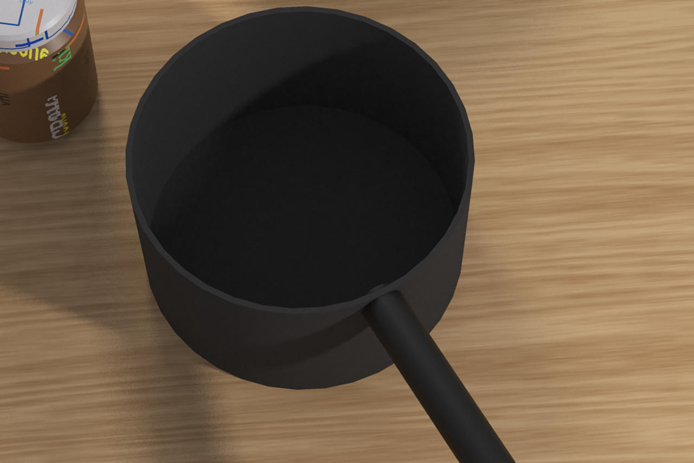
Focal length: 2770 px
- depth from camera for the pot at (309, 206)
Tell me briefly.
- Measured from the camera, the pot at (309, 206) is 1.43 m away.
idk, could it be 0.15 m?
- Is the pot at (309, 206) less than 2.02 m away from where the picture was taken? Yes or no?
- Yes
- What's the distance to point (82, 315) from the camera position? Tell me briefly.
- In camera coordinates, point (82, 315) has a depth of 1.41 m.
